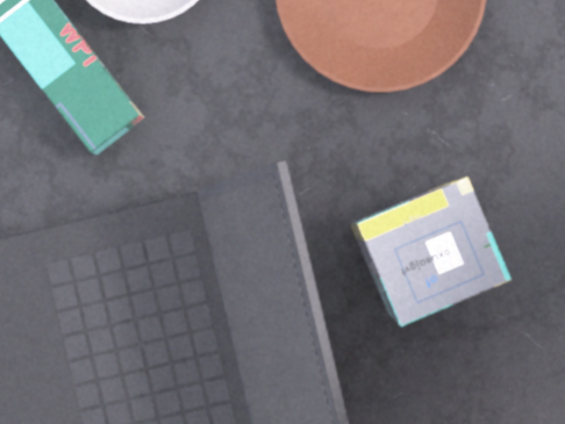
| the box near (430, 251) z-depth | 1.07 metres |
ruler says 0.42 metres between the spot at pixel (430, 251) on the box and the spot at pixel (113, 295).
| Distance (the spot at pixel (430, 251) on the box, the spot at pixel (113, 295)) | 0.42 metres |
